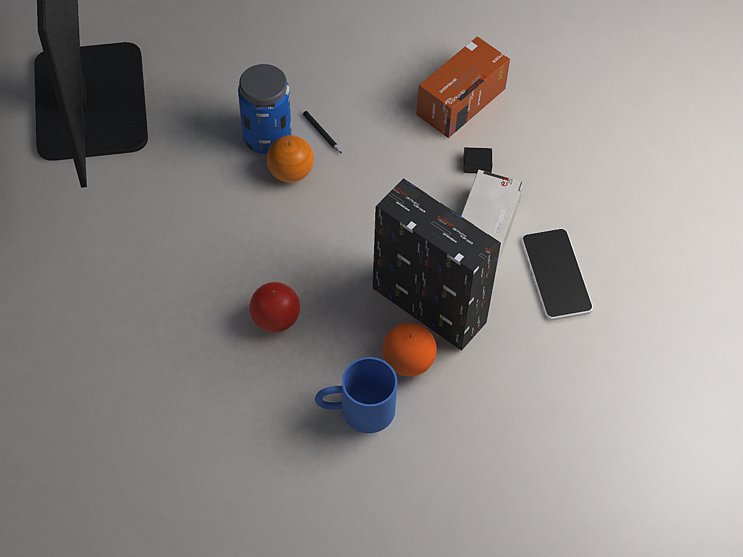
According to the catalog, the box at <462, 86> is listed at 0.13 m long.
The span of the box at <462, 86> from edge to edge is 0.08 m.
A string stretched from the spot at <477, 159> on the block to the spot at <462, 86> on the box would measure 0.1 m.
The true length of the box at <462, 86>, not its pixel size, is 0.13 m.
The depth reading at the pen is 1.76 m.
